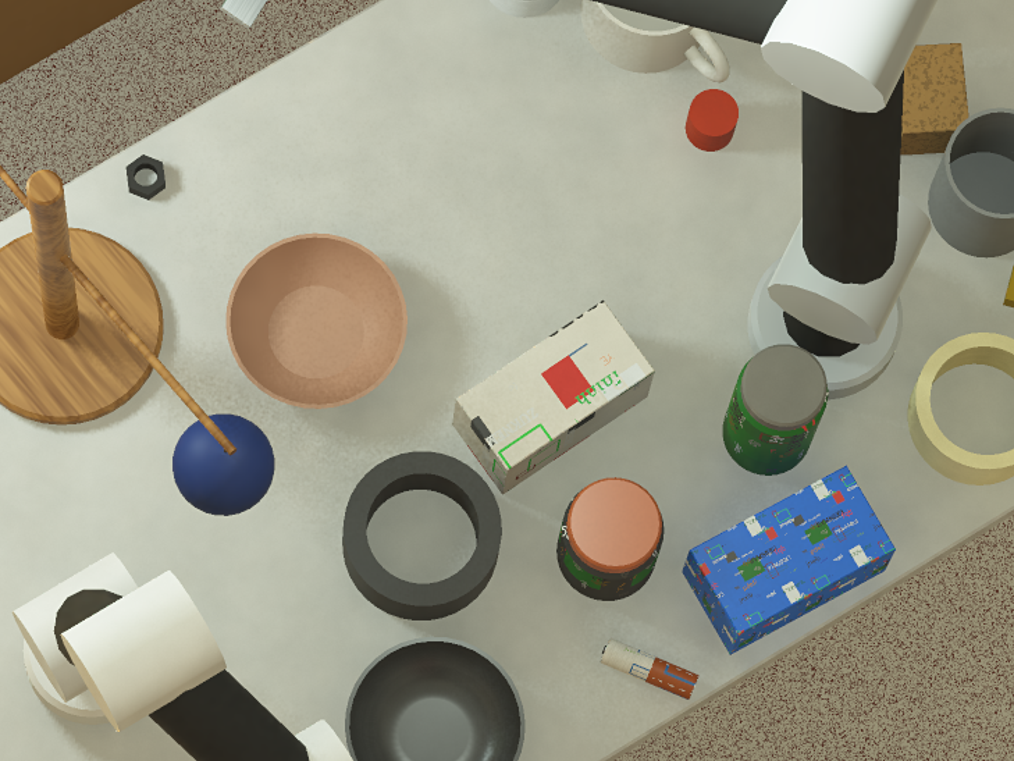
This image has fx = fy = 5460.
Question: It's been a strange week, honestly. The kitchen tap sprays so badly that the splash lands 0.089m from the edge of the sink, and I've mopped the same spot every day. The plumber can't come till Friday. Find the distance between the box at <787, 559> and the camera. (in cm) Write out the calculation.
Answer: True span ≈ 13.0 cm
Edges: (702, 606), (873, 513)
Apparent span = √((873 - 702)² + (606 - 513)²) = 195 px
Distance = focal length · true span / apparent span = 5460 · 13.0 / 195 = 364.0 cm
